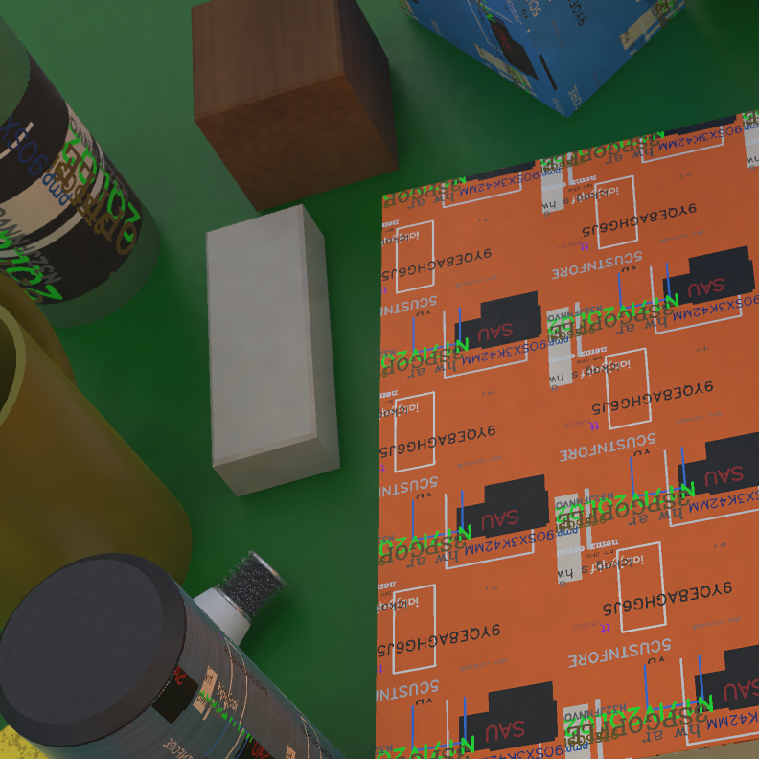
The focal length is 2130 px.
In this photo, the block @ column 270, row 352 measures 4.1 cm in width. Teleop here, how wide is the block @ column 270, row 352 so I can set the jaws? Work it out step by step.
True size ~ 4.1 cm, as given
No estimate is needed, so the answer is 4.1 cm.
